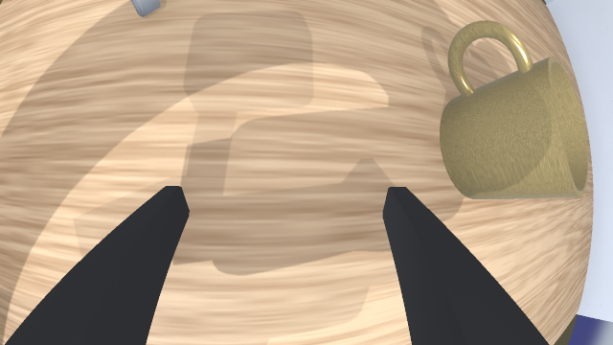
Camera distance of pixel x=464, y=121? around 124 mm
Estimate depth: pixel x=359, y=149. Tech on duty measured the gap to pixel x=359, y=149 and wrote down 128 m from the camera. 128 m can't be right. It looks like about 128 mm.
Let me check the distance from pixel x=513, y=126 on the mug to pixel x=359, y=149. around 83 mm
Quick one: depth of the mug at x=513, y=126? around 90 mm
